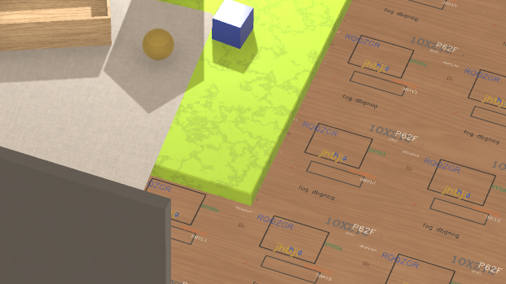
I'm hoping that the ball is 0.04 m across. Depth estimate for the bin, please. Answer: Depth: 4.88 m.
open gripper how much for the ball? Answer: Looks like 0.05 m.
